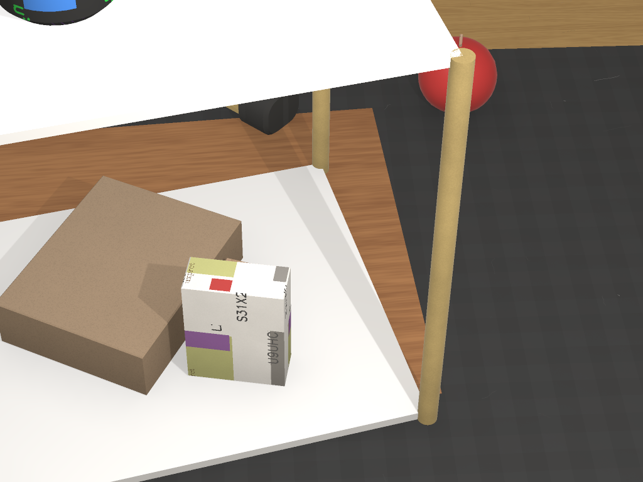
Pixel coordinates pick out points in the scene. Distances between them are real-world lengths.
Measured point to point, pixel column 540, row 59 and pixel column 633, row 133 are 11 cm apart.
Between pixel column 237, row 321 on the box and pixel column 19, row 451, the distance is 16 cm.
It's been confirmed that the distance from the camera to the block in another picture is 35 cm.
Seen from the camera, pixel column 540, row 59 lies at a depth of 117 cm.
